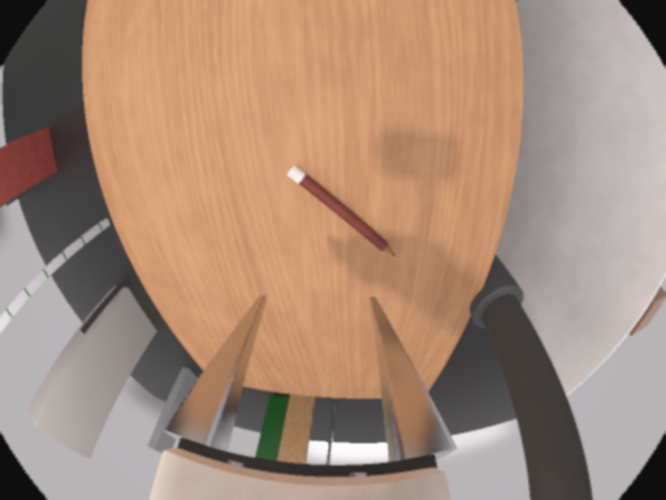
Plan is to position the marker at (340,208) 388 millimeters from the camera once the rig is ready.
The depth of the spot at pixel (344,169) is 220 millimeters.
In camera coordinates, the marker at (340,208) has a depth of 229 millimeters.
